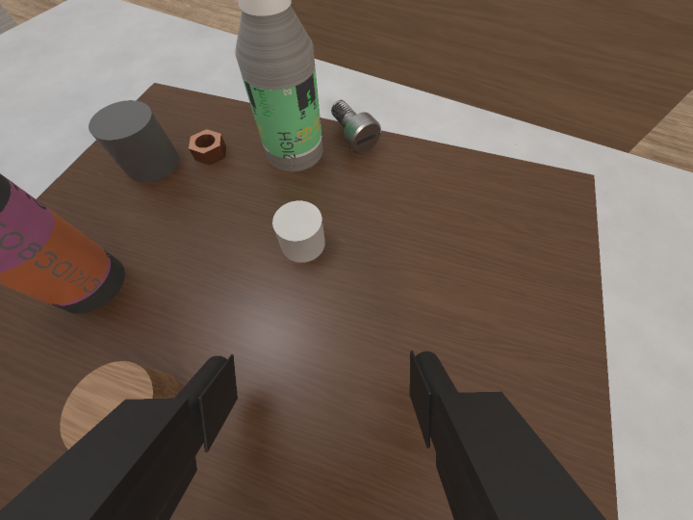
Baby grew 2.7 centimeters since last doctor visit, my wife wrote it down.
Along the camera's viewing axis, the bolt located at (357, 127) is 24.8 centimeters out.
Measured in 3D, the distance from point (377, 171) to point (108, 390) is 22.7 centimeters.
